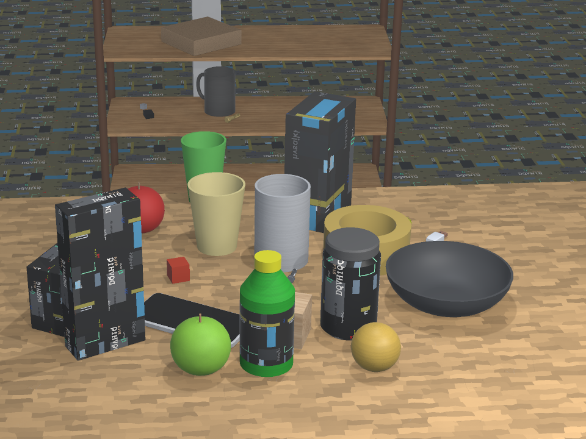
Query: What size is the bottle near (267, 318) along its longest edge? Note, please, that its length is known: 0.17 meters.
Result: 0.17 meters.
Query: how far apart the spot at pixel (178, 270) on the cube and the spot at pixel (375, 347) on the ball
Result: 0.37 meters.
